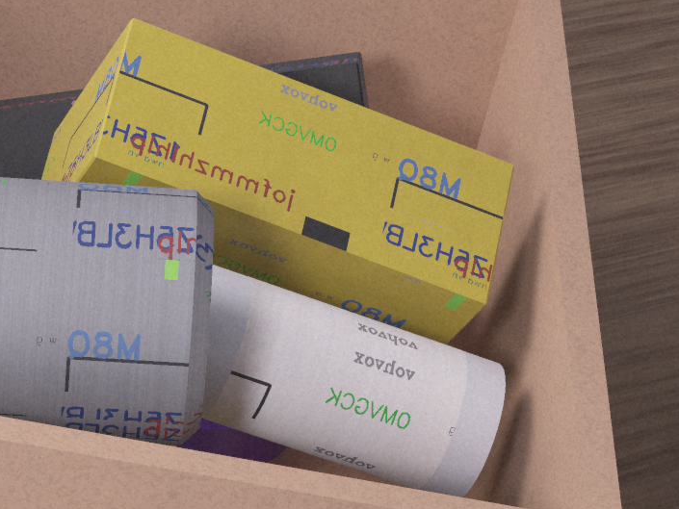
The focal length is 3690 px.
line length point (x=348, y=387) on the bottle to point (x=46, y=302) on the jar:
0.15 metres
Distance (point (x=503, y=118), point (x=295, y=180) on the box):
0.2 metres
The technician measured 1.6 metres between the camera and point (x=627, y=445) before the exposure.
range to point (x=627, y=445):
1.6 metres
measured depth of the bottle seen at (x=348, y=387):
1.34 metres
